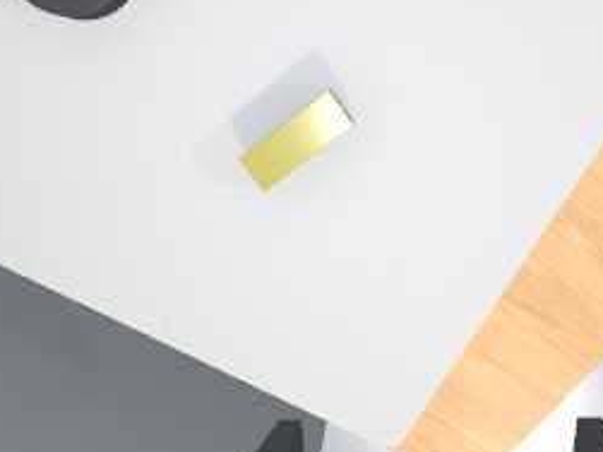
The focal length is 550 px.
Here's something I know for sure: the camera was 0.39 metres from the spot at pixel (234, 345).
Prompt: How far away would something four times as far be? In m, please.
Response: 1.56

